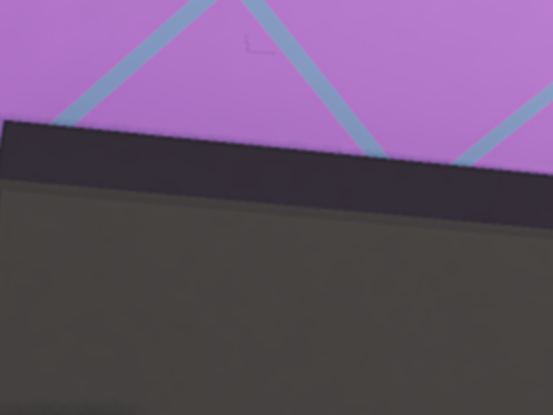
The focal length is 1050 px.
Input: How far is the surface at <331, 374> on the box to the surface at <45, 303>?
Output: That's roughly 0.03 meters.
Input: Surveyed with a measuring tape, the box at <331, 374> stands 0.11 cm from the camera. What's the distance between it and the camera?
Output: That 0.11 cm doesn't fit this picture. I'd estimate 0.109 meters.
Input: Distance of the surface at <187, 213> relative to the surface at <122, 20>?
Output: ~0.027 meters
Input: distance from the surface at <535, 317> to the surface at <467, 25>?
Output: roughly 0.034 meters
